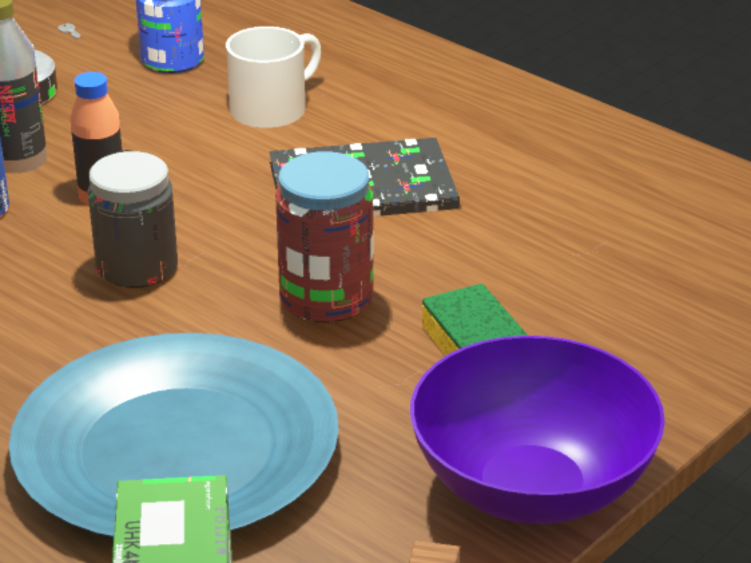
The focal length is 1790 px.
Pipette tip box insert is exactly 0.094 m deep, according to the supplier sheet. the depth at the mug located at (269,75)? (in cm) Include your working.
True size ≈ 8.5 cm
Edges: (229, 77), (309, 77)
Size in pixels = 309 - 229 = 80 px
Depth = focal length · true size / size in pixels = 1790 · 8.5 / 80 = 190.2 cm
